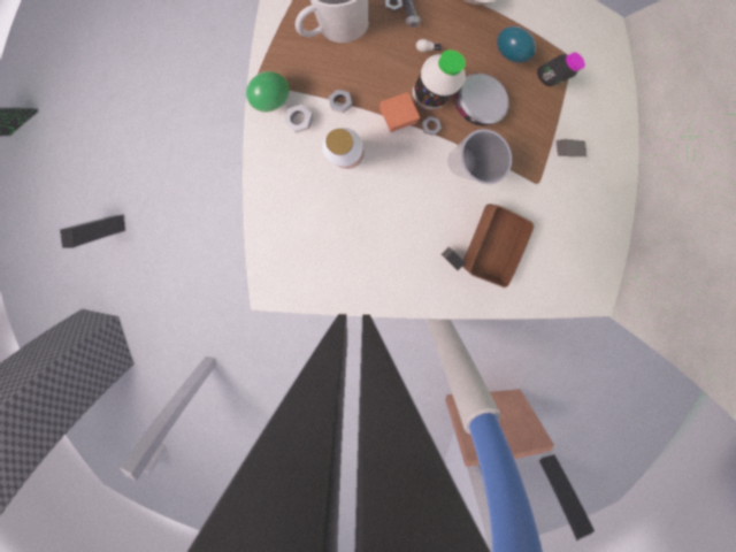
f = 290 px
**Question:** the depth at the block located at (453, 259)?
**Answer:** 43.2 centimeters.

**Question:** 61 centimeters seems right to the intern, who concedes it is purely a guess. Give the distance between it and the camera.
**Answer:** 43.2 centimeters.

